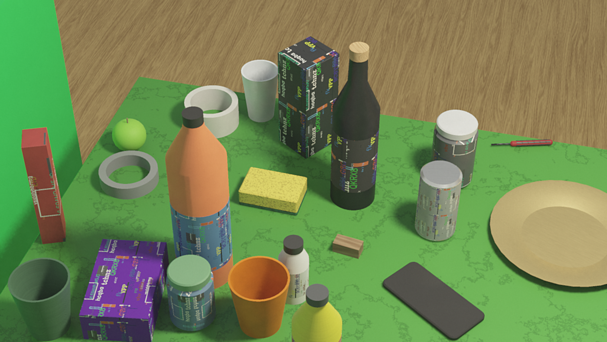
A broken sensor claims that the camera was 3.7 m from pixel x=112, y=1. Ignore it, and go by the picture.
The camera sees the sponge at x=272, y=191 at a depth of 1.74 m.
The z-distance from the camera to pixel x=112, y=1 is 4.04 m.
